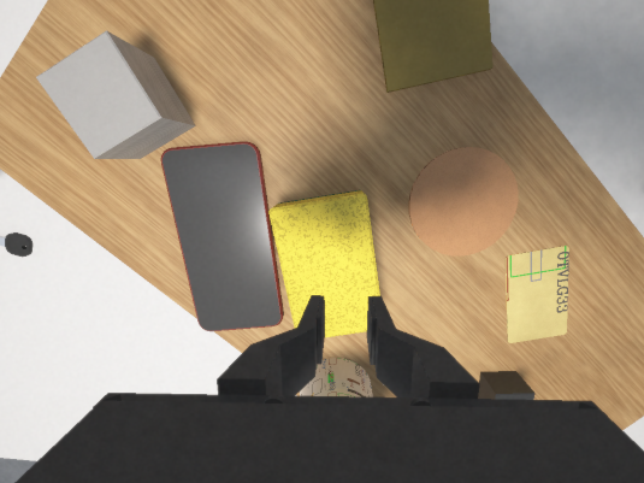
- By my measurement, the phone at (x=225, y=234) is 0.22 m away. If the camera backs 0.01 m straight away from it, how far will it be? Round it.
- That would be 0.23 m.
